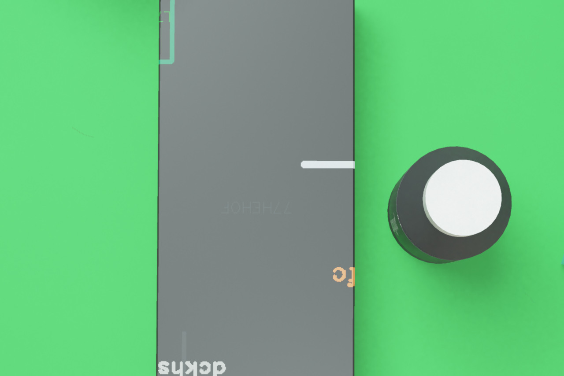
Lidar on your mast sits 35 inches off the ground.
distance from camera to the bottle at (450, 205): 26 inches
